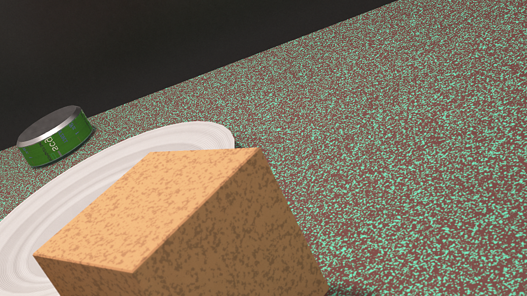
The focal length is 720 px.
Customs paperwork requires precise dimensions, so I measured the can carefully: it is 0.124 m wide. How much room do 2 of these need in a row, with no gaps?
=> 0.248 m.
